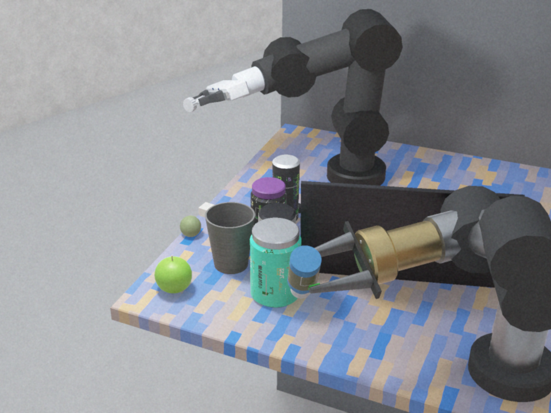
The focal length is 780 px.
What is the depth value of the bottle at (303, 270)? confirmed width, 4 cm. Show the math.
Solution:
Physical size = 4.0 cm (your figure)
Opposite edges: (289, 269), (318, 274)
Apparent size = sqrt((318 - 289)^2 + (274 - 269)^2) = 29 px
Distance from the camera = focal length * physical size / apparent size = 780 * 4.0 / 29 = 107.6 cm
